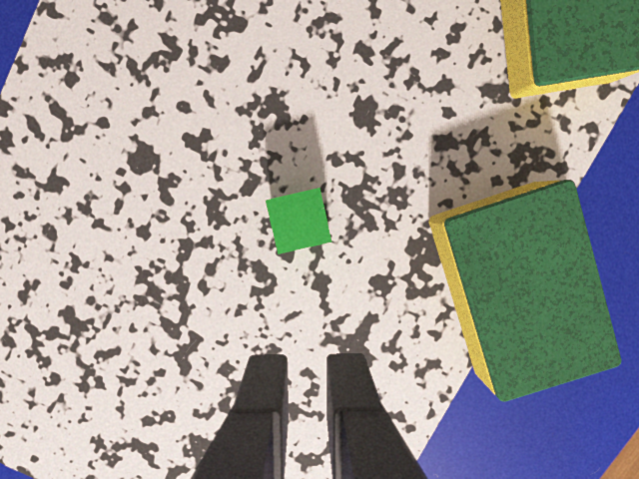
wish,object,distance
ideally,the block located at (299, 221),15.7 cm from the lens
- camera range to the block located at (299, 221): 21.5 cm
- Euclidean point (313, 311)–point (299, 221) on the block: 6.8 cm
